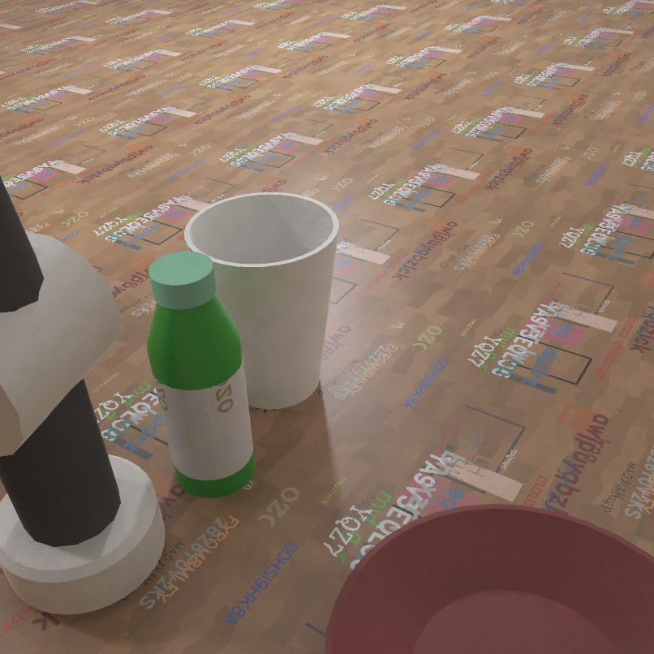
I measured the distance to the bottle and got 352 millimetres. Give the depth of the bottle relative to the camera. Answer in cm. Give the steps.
Distance = 35.2 cm (your figure)
So the depth is 35.2 cm.
